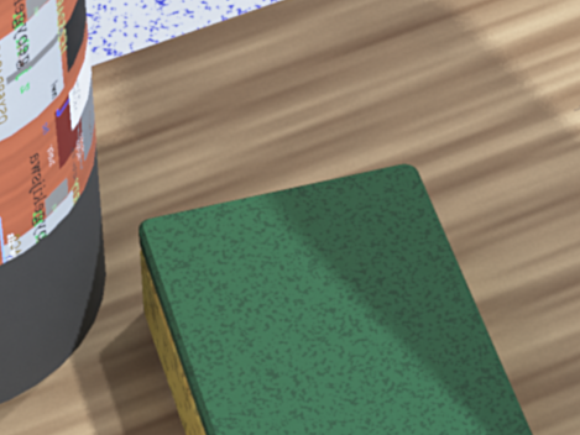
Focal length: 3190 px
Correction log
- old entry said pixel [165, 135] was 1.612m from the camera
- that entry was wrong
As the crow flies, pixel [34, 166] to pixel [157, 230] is 0.042m.
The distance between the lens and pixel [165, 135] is 0.688m.
